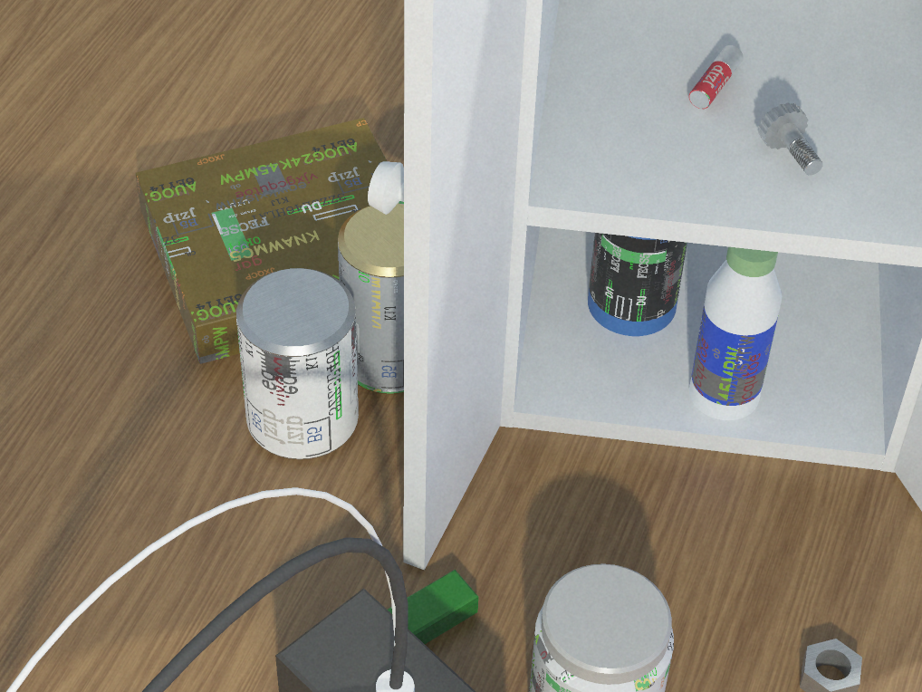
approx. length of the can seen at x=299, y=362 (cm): 12.5
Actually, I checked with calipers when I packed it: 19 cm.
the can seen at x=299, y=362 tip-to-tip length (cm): 19
